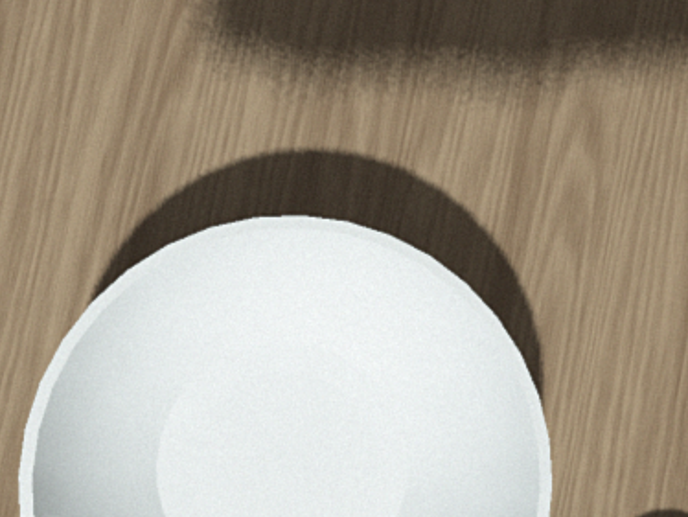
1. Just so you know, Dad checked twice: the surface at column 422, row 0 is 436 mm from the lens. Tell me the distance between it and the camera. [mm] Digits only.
436
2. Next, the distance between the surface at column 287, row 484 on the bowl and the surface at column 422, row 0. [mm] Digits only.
191
